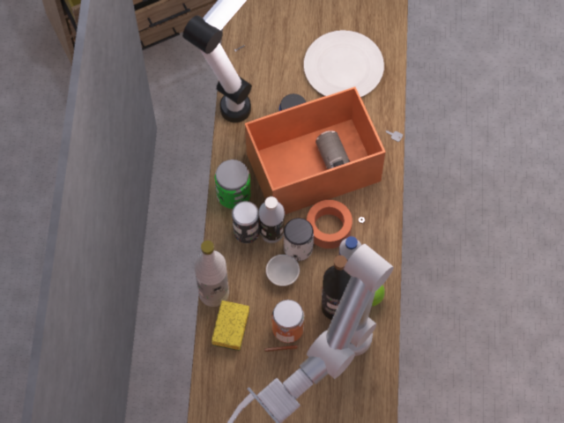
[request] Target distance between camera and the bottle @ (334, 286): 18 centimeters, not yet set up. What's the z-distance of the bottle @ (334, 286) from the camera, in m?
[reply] It's about 3.14 metres away.
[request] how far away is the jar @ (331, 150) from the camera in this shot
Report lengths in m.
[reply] The depth is 3.44 metres.
